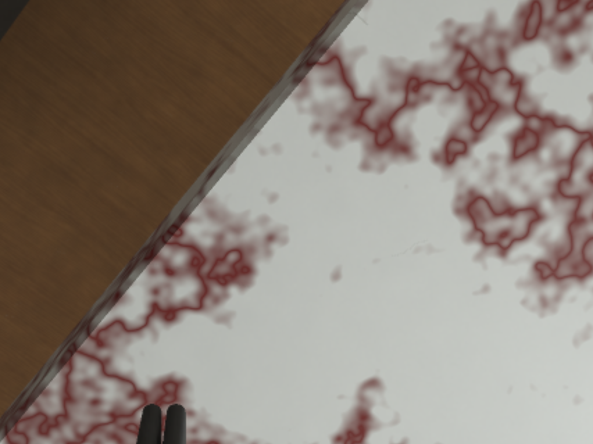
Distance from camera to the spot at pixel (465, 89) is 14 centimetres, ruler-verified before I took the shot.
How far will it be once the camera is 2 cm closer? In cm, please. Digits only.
12

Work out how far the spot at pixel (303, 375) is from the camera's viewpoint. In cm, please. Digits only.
15.5

